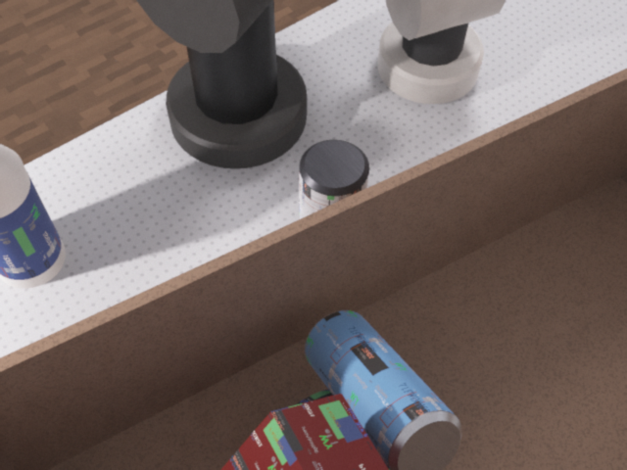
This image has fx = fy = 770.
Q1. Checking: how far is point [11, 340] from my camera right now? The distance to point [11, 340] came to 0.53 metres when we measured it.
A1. 0.53 metres

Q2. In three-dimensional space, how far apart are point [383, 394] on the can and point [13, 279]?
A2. About 0.289 metres

